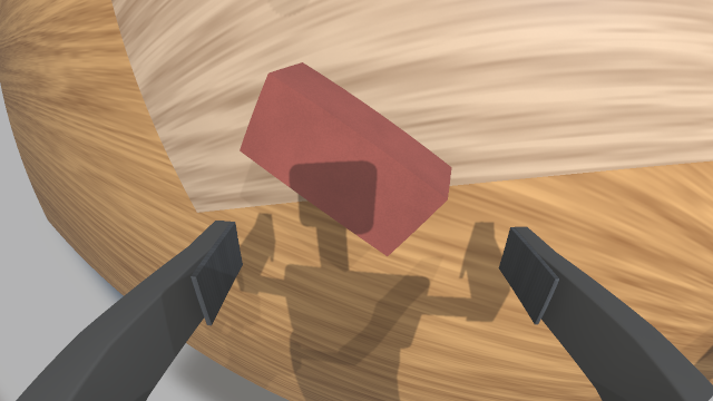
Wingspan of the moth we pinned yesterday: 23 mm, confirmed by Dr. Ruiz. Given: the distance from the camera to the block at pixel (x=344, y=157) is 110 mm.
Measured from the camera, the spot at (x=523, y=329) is 165 mm away.
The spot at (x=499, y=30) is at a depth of 90 mm.
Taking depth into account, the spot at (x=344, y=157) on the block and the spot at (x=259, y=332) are 257 mm apart.
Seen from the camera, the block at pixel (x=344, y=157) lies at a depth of 110 mm.
